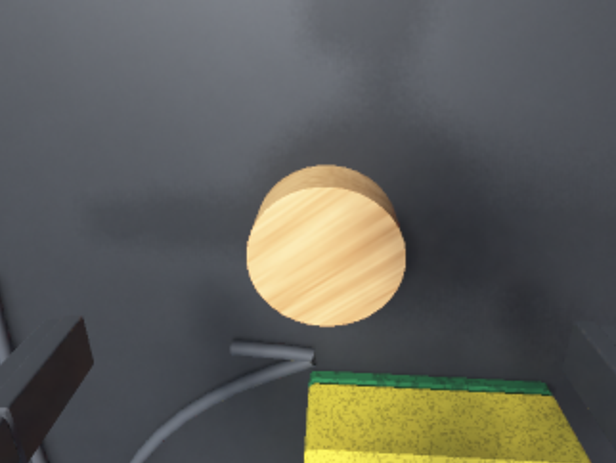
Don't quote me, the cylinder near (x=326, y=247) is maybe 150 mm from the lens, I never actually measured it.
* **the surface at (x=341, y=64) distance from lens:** 134 mm.
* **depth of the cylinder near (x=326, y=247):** 140 mm.
